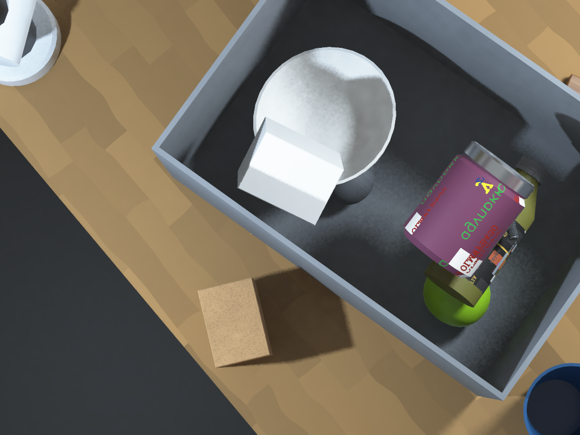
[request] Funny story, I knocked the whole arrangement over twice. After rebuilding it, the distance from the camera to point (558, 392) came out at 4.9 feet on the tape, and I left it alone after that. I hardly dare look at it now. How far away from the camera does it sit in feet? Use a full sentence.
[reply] Relative to the camera, point (558, 392) sits at a depth of 4.9 feet.
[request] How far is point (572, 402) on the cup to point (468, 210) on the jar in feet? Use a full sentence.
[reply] Taking depth into account, point (572, 402) on the cup and point (468, 210) on the jar are 0.9 feet apart.
